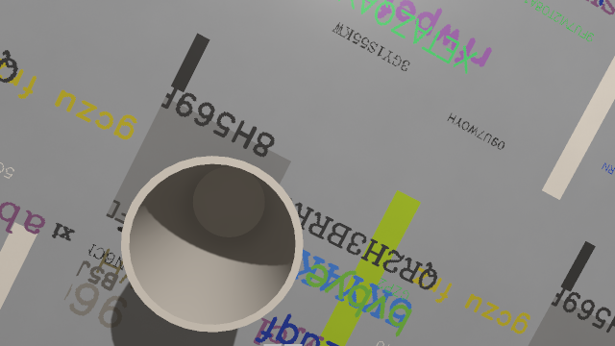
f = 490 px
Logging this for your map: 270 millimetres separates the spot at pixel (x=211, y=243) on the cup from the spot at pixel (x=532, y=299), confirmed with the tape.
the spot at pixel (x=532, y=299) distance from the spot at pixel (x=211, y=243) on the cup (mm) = 270
